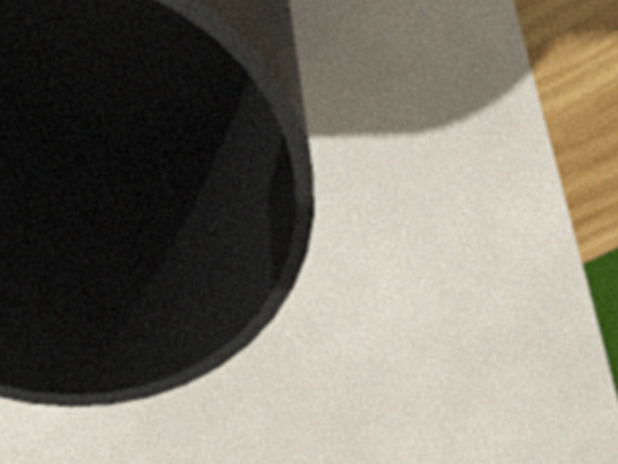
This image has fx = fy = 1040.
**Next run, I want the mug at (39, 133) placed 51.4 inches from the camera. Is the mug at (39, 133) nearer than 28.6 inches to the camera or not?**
yes

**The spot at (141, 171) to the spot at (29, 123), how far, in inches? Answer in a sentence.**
That's roughly 1.3 inches.

